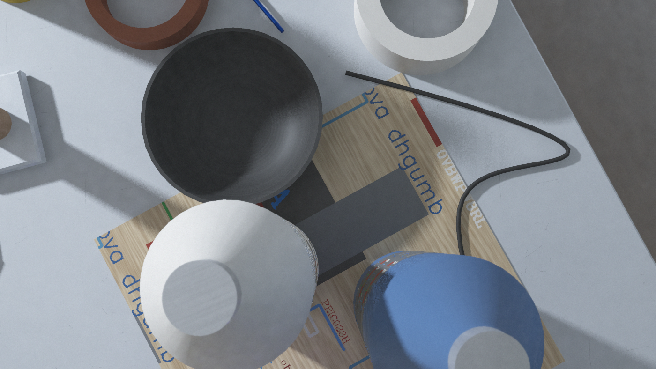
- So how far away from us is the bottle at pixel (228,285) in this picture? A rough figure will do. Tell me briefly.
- About 29 cm.
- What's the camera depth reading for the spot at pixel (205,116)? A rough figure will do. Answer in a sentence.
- I'd say 61 cm.
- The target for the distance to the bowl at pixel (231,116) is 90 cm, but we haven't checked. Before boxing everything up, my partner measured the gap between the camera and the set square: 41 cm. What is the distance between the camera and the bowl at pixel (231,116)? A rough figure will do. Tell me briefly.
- Approximately 61 cm.
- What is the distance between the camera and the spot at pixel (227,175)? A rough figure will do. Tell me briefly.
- Approximately 60 cm.
